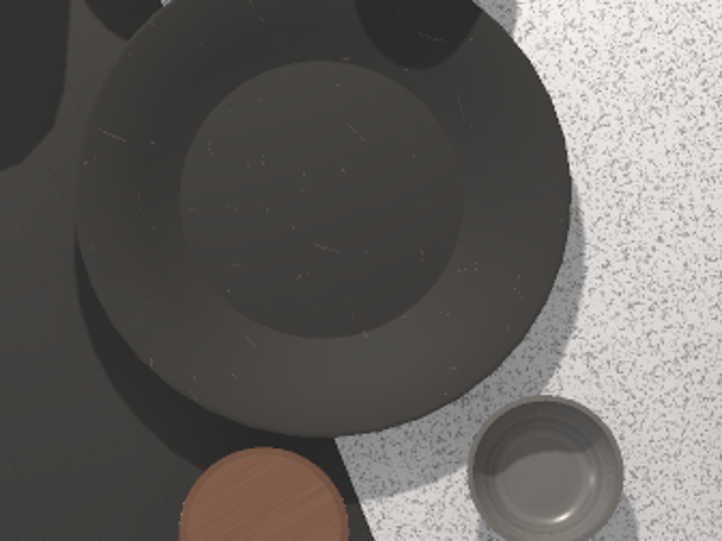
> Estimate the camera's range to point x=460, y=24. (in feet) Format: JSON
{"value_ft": 5.7}
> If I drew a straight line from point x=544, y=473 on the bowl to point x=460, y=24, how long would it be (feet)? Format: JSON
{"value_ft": 0.8}
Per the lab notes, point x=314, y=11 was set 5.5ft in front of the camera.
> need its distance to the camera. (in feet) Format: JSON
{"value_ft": 5.5}
